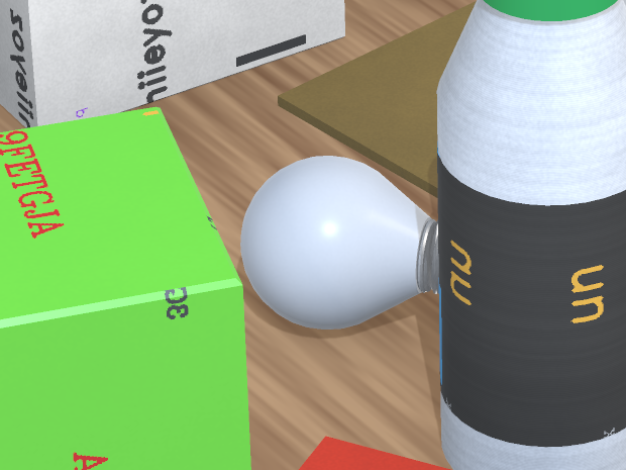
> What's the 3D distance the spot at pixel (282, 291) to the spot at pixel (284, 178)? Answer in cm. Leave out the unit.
2.5
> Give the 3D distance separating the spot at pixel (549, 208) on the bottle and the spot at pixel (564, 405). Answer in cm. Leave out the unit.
4.9
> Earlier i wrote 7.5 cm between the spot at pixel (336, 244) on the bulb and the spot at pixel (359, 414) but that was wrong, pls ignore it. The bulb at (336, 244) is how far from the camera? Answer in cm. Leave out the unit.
85.6
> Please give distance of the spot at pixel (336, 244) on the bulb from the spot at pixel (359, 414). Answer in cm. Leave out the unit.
3.8
